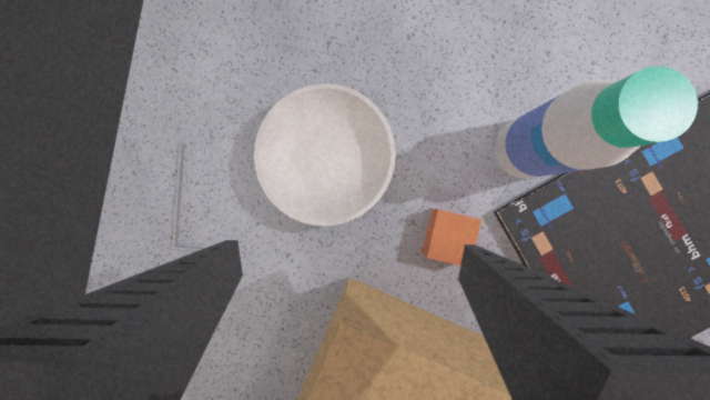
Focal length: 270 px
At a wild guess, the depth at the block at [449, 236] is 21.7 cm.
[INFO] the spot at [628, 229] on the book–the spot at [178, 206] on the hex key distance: 31.9 cm.
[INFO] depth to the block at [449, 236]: 17.8 cm.
